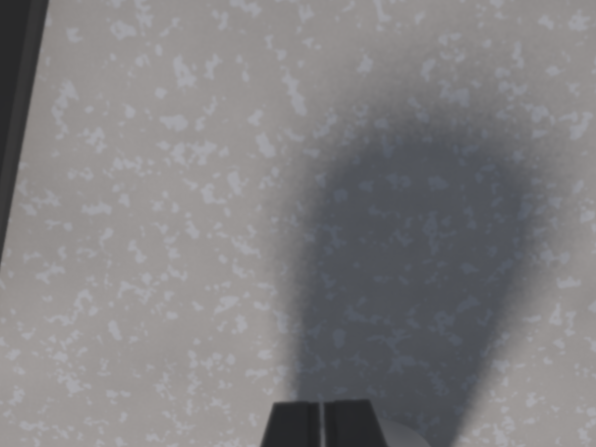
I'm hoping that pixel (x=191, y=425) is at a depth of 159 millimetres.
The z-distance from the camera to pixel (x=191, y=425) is 213 millimetres.
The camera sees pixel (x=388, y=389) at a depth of 207 millimetres.
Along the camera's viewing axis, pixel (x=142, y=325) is 197 millimetres out.
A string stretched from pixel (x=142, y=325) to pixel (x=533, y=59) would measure 144 millimetres.
